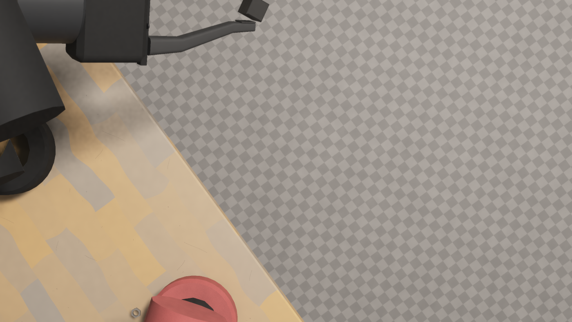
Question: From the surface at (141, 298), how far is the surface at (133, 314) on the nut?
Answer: The surface at (133, 314) on the nut and the surface at (141, 298) are 2 cm apart.

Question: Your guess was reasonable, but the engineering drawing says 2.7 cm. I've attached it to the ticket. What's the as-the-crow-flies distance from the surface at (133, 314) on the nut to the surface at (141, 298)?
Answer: In the real scene, the surface at (133, 314) on the nut and the surface at (141, 298) are separated by 2.7 cm, point to point.

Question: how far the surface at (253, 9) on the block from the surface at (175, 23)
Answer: From the surface at (253, 9) on the block to the surface at (175, 23) it is 145.5 cm.

